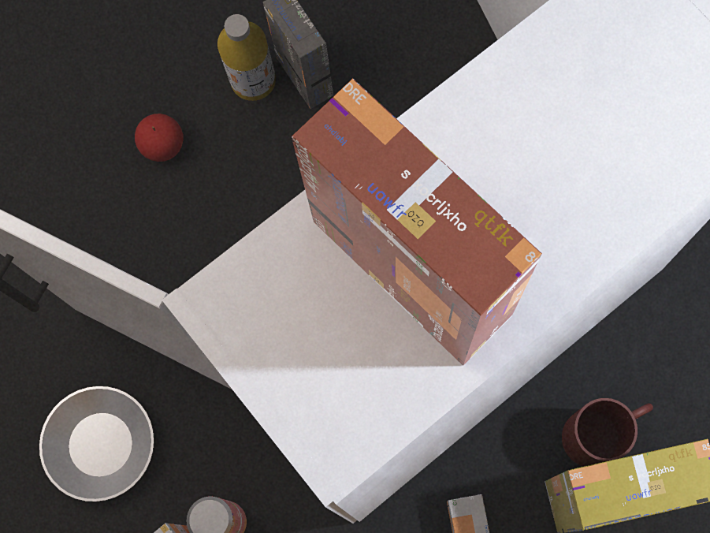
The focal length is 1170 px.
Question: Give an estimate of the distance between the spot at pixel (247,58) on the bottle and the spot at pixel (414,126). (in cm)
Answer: The straight-line distance between the spot at pixel (247,58) on the bottle and the spot at pixel (414,126) is 54.7 cm.

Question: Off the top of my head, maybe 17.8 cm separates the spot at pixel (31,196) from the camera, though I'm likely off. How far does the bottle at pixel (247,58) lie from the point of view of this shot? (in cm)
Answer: Seen from the camera, the bottle at pixel (247,58) lies at a depth of 147.8 cm.

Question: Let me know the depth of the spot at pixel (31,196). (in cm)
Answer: The spot at pixel (31,196) has a depth from the camera of 157.7 cm.

